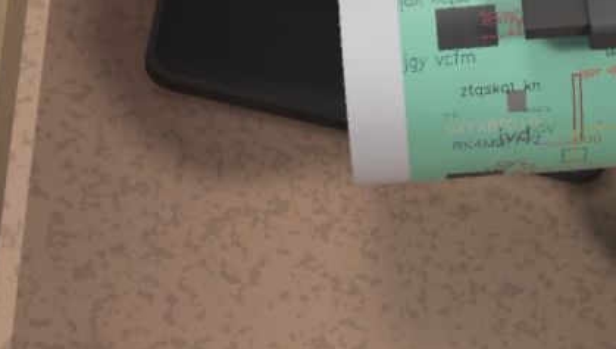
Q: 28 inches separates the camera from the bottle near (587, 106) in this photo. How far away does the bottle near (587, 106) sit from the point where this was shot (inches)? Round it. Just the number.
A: 28
